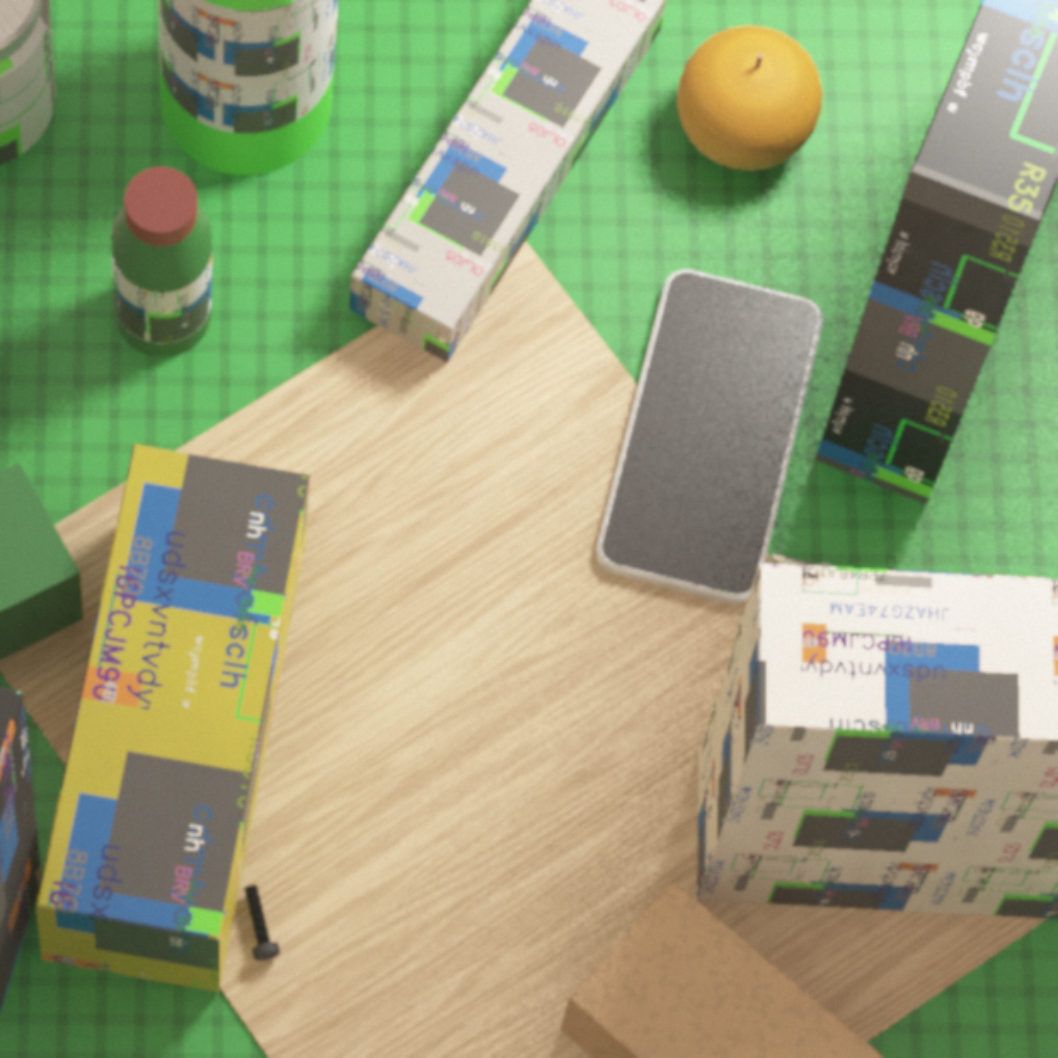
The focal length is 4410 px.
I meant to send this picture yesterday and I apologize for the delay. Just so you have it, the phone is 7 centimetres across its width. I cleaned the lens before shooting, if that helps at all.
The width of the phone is 7 centimetres.
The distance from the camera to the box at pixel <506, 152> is 192 centimetres.
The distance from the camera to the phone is 190 centimetres.
